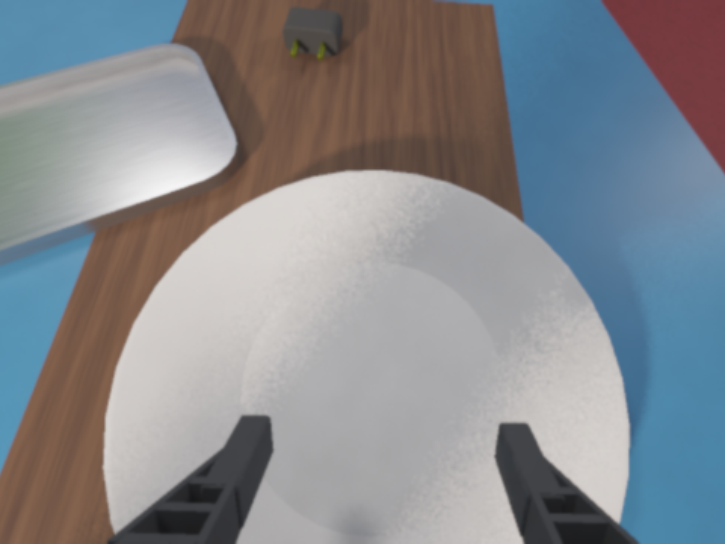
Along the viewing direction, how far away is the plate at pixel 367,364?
0.18 m or so.

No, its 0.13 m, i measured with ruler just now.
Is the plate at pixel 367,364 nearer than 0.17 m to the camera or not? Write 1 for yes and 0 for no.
1

